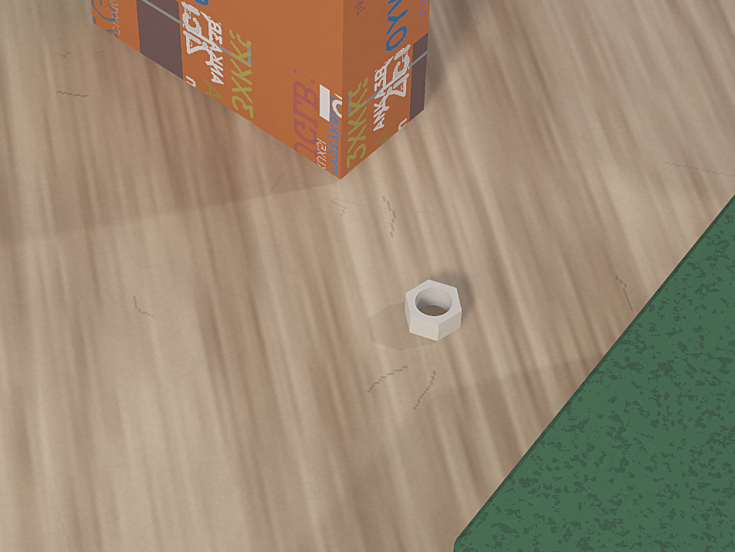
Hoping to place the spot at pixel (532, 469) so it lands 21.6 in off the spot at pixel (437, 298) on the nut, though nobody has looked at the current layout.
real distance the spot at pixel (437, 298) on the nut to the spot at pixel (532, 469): 3 in
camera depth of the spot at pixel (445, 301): 16.2 in
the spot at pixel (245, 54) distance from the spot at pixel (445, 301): 2.5 in
